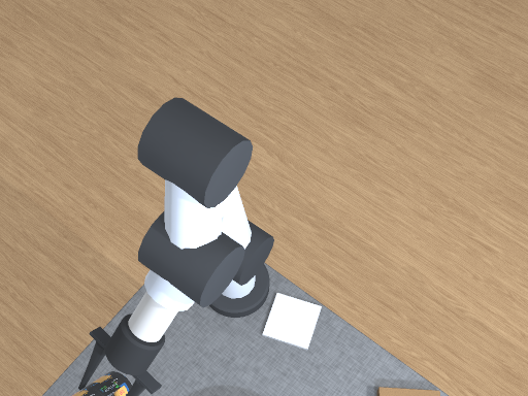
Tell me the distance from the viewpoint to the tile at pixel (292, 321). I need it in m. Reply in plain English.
I'd say 1.45 m.
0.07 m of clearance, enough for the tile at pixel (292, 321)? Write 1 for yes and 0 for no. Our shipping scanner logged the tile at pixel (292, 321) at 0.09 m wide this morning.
0.
